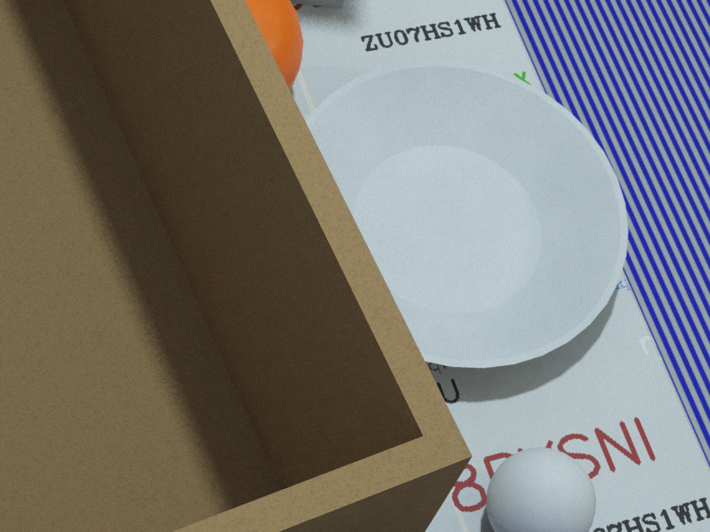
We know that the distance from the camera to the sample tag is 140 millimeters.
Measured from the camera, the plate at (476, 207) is 635 millimeters away.
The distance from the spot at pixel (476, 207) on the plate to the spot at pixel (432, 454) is 247 millimeters.
